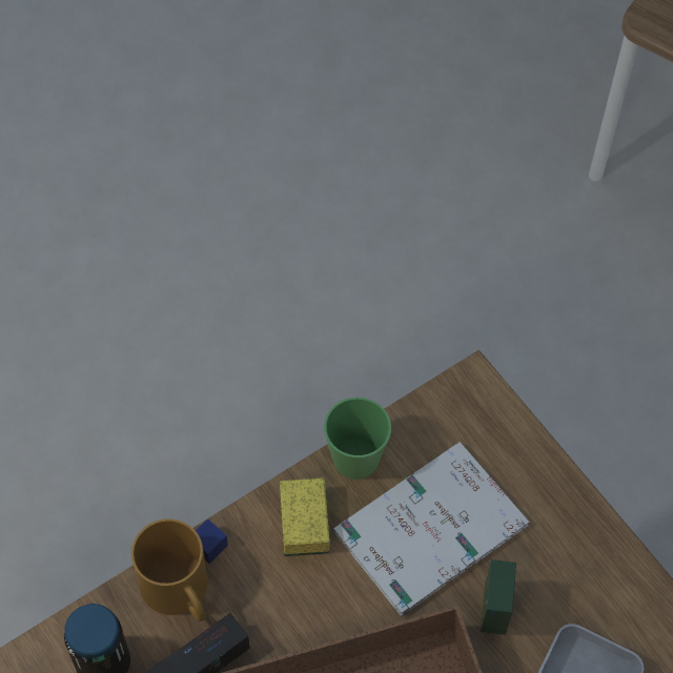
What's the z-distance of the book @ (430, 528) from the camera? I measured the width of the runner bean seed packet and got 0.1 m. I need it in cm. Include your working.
True size ≈ 14.3 cm
Edge pixels: (400, 483), (463, 571)
Apparent size = √((463 - 400)² + (571 - 483)²) = 108 px
Focal length ≈ 1600 px
Distance = focal length · true size / apparent size = 1600 · 14.3 / 108 = 211.9 cm
